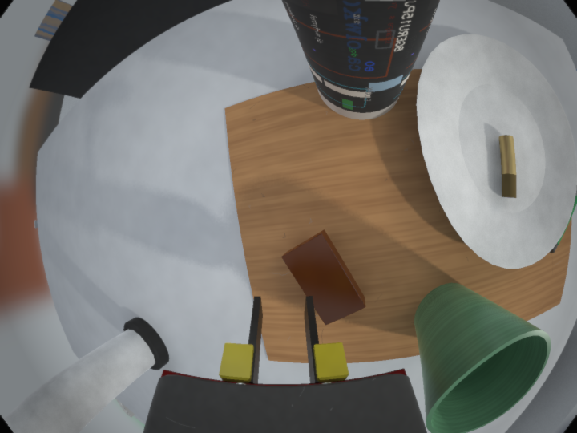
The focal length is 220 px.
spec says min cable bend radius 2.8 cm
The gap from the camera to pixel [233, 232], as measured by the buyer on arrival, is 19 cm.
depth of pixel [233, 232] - 19 cm
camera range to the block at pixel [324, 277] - 15.1 cm
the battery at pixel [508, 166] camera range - 10.3 cm
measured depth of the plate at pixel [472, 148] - 12.2 cm
